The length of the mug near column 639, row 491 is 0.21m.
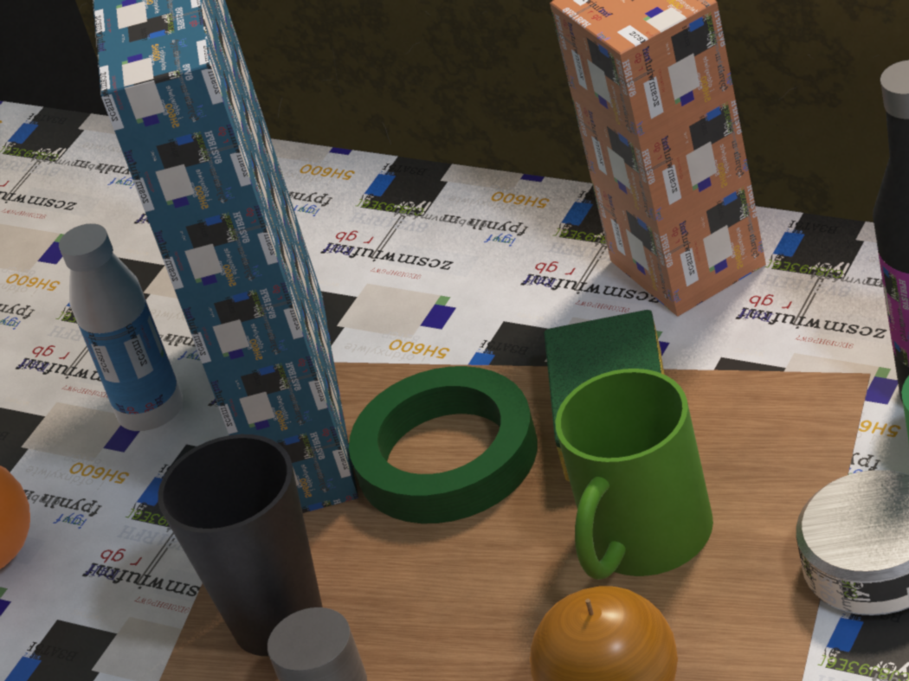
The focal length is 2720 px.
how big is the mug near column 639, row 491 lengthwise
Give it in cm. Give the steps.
Real size ≈ 21.0 cm (your figure)
So the length is 21.0 cm.
